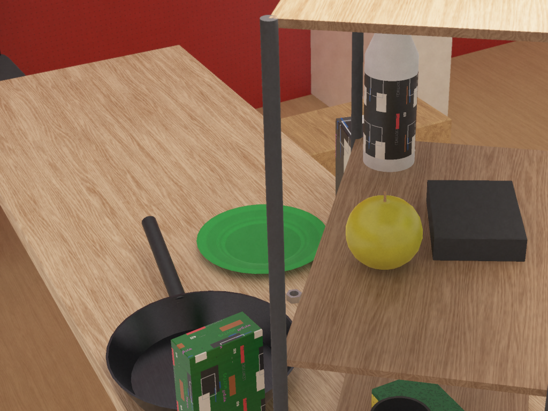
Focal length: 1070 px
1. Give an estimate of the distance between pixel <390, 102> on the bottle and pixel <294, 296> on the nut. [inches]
Around 17 inches
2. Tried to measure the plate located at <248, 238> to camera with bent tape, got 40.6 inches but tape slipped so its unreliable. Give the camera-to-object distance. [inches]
Around 63.6 inches
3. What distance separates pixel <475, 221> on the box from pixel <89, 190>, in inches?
Around 35.4 inches
